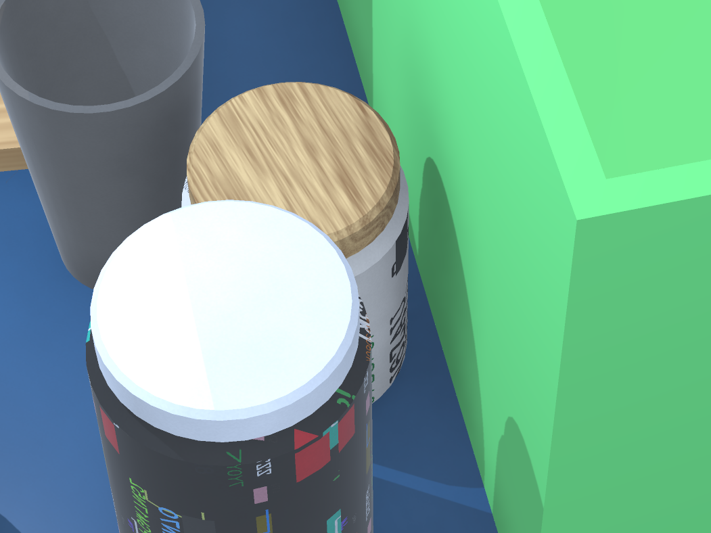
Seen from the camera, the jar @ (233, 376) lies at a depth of 600 mm.
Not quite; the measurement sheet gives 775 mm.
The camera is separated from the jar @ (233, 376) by 775 mm.
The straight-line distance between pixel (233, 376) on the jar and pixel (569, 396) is 117 mm.
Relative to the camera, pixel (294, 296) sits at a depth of 795 mm.
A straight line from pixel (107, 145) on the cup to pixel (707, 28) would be 345 mm long.
